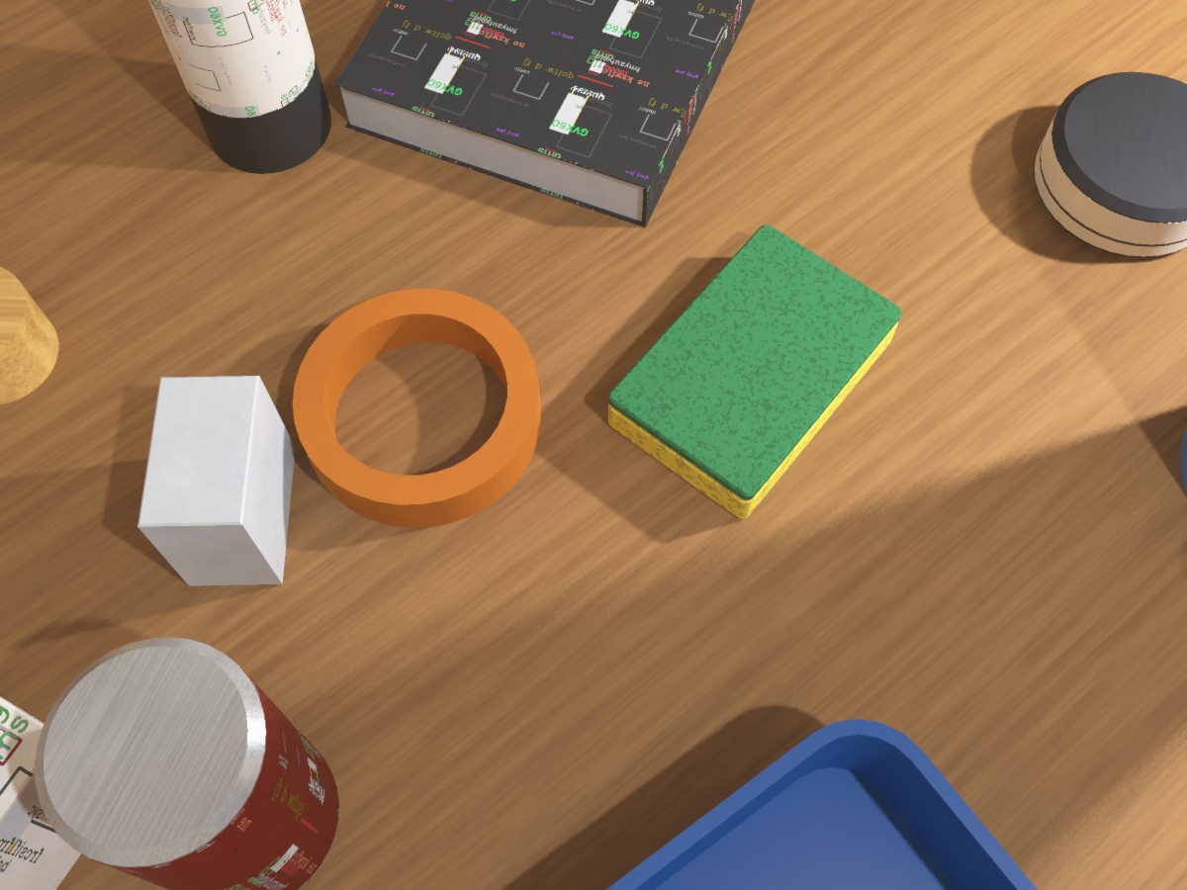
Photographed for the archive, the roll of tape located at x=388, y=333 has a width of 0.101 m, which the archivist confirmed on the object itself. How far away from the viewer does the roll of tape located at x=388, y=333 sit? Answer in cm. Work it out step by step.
Actual size = 10.1 cm, as given
Opposite edges: (309, 460), (530, 354)
Size in pixels = sqrt((530 - 309)^2 + (460 - 354)^2) = 245 px
Focal length: about 1260 px
Distance from the camera = focal length * actual size / size in pixels = 1260 * 10.1 / 245 = 51.9 cm
